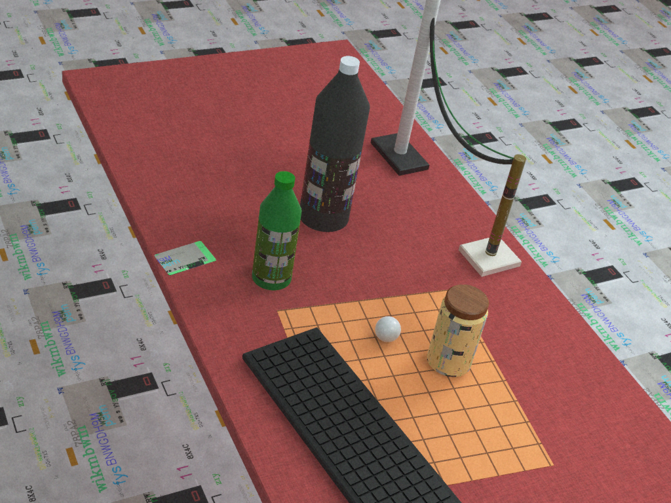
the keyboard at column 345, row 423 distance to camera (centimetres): 148
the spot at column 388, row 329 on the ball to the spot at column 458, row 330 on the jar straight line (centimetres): 13
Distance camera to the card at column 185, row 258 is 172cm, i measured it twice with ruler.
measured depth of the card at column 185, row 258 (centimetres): 172
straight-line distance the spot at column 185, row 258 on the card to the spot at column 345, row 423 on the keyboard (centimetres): 42
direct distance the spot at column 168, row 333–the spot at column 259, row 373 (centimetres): 100
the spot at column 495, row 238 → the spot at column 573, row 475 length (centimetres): 45
